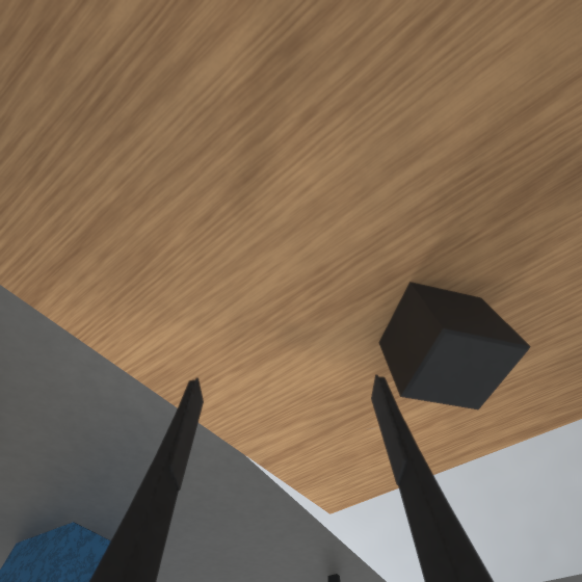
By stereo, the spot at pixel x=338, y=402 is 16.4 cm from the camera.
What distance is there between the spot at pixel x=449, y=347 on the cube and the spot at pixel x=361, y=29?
9.7 cm
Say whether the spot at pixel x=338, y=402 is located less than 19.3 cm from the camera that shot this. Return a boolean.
True
